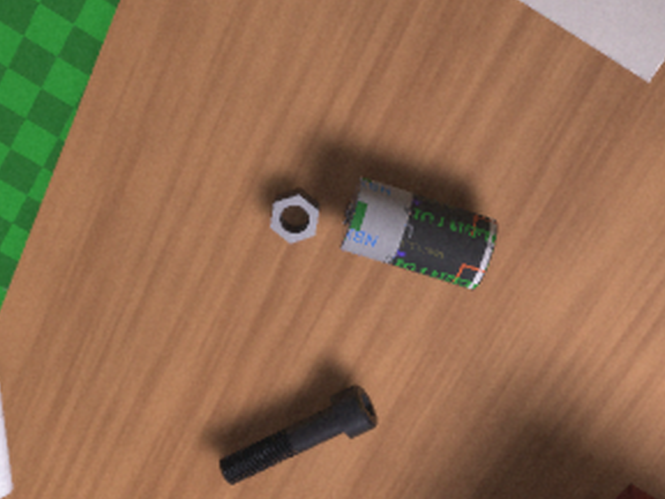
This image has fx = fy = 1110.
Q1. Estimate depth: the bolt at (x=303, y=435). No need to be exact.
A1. 42 cm

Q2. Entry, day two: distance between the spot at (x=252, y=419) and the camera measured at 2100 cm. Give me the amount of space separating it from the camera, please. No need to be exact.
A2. That 2100 cm doesn't fit this picture. I'd estimate 43 cm.

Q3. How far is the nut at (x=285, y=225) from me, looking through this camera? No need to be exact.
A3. 40 cm

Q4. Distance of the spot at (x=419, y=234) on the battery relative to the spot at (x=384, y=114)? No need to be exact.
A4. 4 cm

